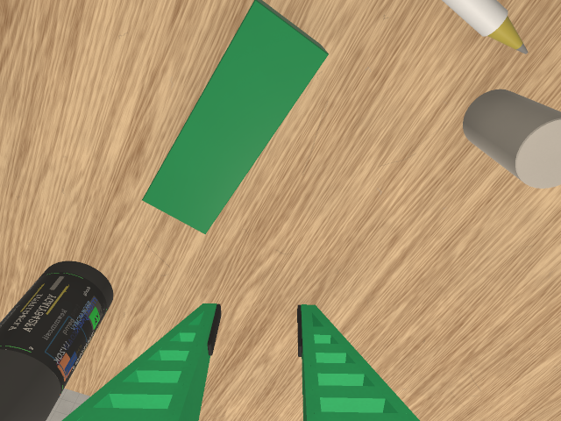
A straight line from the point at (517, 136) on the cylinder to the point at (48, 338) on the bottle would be 12.5 inches long.
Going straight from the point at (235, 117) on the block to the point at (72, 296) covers 7.7 inches.
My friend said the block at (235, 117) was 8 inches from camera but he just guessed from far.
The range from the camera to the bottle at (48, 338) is 10.4 inches.
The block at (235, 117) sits 8.7 inches from the camera.
